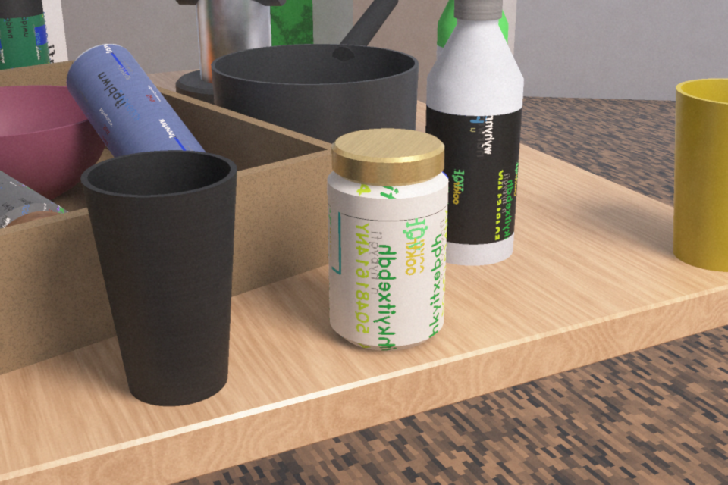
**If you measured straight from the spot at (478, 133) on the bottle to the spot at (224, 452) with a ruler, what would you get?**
0.253 meters

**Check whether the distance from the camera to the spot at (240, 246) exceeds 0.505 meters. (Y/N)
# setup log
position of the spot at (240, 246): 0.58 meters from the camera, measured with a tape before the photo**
Y

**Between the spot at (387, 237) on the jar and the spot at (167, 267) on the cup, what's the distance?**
0.12 meters

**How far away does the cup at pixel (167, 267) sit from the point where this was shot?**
0.431 meters

